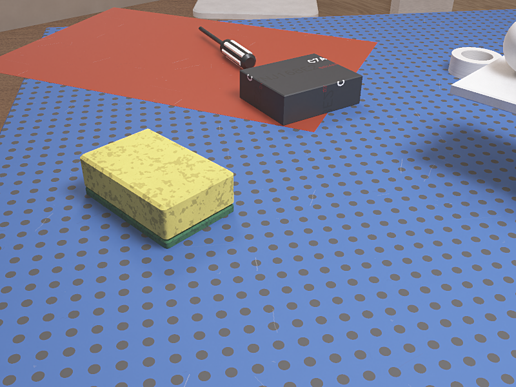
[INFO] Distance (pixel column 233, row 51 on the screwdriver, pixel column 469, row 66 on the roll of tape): 240mm
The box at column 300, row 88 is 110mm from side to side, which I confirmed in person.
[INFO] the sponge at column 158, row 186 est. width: 66mm
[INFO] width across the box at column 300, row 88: 110mm
